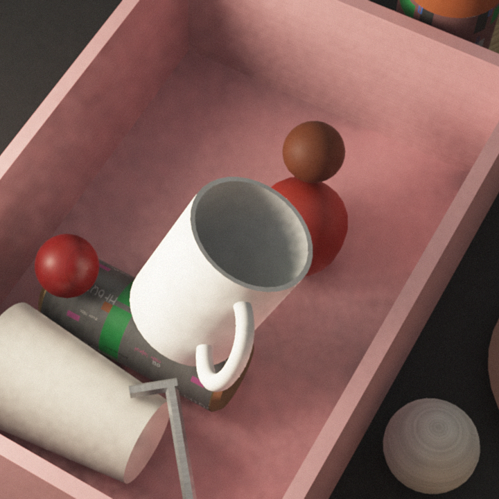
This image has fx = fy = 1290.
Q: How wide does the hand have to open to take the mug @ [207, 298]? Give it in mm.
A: 73mm.
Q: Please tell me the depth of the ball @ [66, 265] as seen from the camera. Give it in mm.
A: 779mm.
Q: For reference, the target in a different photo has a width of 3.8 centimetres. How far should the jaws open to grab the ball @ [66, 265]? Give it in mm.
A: 39mm.
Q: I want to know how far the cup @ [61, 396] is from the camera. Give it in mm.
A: 757mm.
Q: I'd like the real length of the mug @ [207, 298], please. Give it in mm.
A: 116mm.
